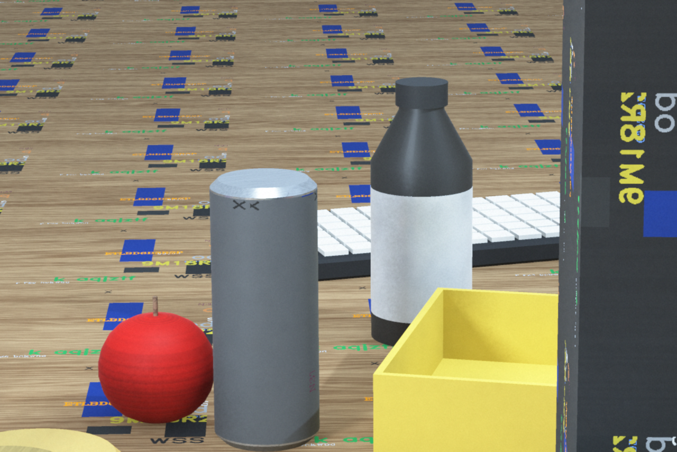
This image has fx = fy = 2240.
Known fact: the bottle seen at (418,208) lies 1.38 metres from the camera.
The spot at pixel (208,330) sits 1.44 metres from the camera.
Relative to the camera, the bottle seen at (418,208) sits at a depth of 1.38 metres.
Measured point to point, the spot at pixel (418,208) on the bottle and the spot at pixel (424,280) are 0.05 metres apart.
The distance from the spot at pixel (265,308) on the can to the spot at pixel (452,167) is 0.23 metres.
